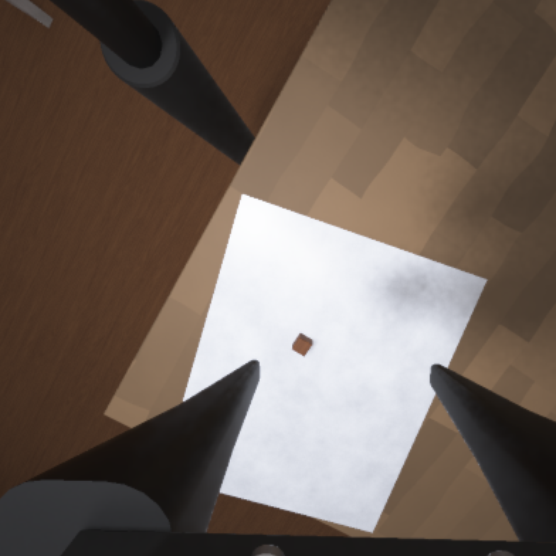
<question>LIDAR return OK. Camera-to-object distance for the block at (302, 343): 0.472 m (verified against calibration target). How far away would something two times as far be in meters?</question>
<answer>0.944 m.</answer>
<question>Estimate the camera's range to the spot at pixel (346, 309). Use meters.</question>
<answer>0.477 m.</answer>
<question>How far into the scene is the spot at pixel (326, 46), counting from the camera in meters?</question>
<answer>0.411 m.</answer>
